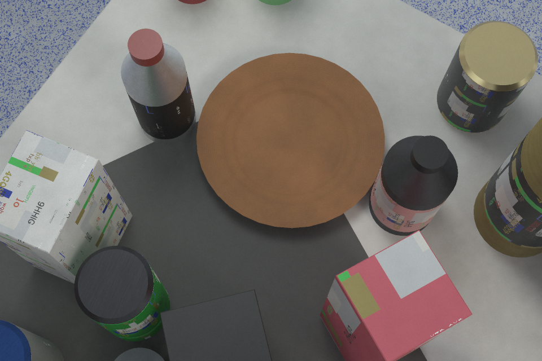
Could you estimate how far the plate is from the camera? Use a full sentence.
Relative to the camera, the plate sits at a depth of 31.8 in.
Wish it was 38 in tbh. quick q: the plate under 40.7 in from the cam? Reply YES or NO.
YES.
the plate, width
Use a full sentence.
The width across the plate works out to 7.6 in.
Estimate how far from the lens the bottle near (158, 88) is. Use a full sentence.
The bottle near (158, 88) sits 27.3 in from the camera.
